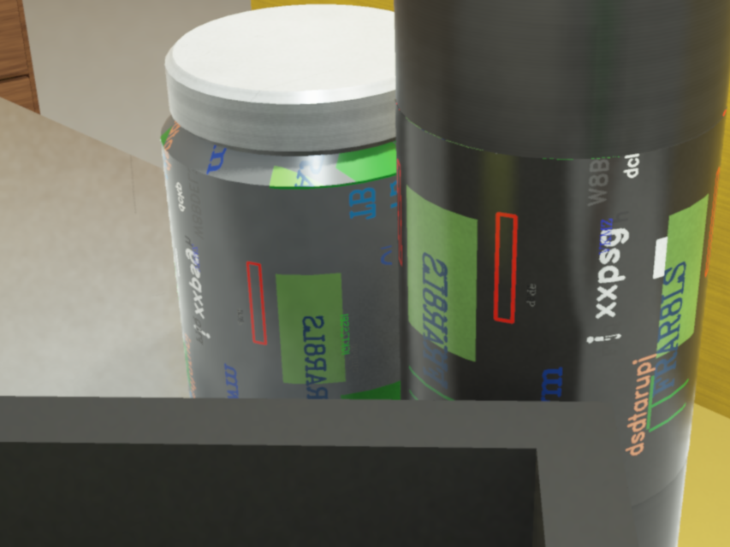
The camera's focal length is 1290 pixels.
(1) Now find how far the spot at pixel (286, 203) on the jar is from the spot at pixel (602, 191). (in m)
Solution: 0.089
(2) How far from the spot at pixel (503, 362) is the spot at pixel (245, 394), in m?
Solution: 0.096
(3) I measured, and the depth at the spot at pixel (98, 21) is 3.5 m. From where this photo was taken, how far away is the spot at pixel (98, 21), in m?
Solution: 3.5
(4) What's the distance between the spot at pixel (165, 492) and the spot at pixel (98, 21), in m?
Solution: 3.43
